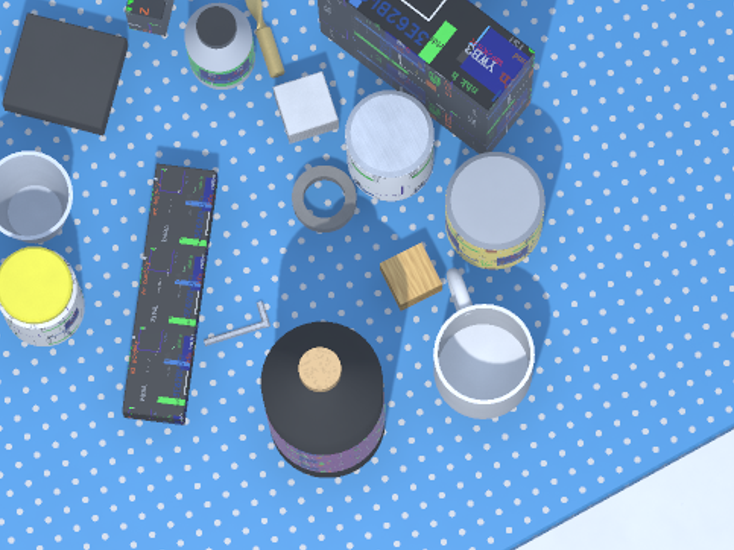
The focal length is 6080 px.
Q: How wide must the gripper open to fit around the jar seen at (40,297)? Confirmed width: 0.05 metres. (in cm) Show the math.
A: Actual size = 5.0 cm (from the question)
No estimate is needed, so the answer is 5.0 cm.
